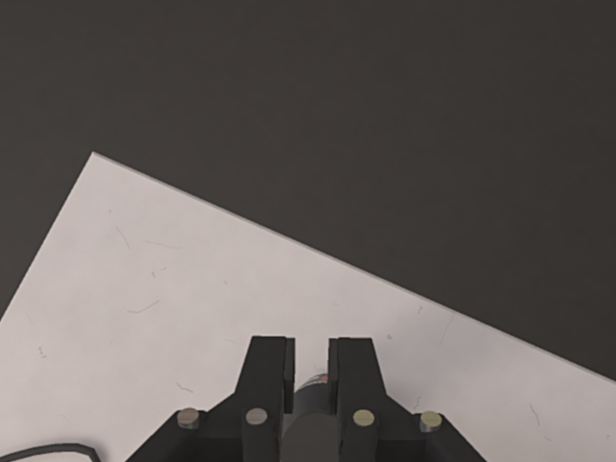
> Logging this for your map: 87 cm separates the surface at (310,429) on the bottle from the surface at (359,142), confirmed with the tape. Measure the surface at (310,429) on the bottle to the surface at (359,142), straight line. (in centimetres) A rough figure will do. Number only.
87
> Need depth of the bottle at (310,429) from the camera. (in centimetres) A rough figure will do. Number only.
22
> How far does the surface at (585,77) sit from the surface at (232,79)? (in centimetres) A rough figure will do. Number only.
67
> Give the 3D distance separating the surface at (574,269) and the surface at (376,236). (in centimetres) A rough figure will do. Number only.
35
